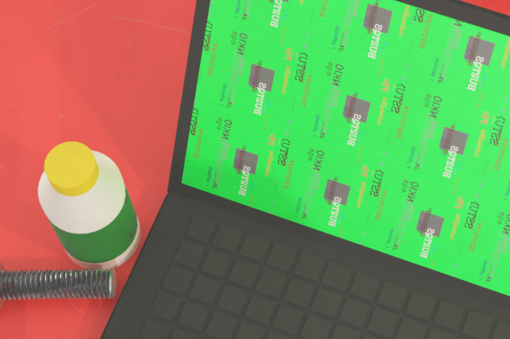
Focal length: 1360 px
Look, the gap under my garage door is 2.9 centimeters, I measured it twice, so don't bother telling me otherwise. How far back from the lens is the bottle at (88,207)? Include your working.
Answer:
Physical size ≈ 5.0 cm
Opposite edges: (50, 221), (126, 189)
Size in the image = √((126 - 50)² + (221 - 189)²) = 82 px
Depth = focal length · physical size / size in the image = 1360 · 5.0 / 82 = 82.9 cm
